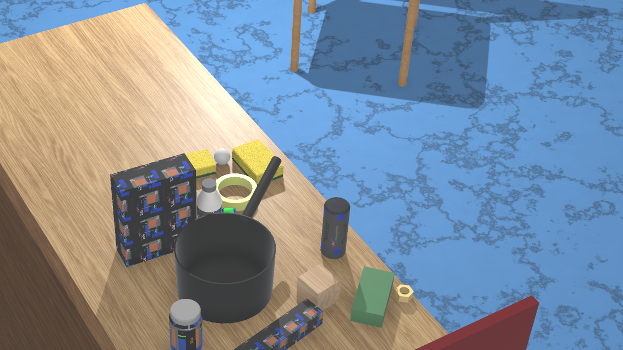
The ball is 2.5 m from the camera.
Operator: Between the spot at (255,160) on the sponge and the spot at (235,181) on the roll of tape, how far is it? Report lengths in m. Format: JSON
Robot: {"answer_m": 0.07}
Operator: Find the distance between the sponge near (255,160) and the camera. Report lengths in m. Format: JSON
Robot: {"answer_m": 2.49}
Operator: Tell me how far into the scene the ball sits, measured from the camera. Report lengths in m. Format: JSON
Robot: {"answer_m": 2.5}
